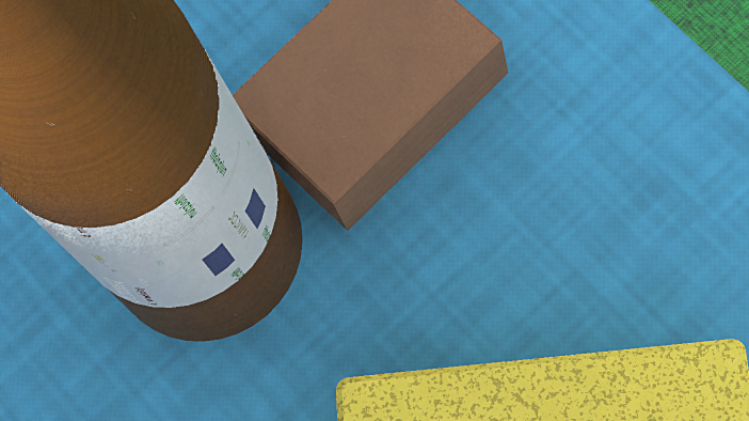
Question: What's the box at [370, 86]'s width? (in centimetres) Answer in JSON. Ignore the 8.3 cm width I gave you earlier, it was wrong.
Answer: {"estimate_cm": 7.2}

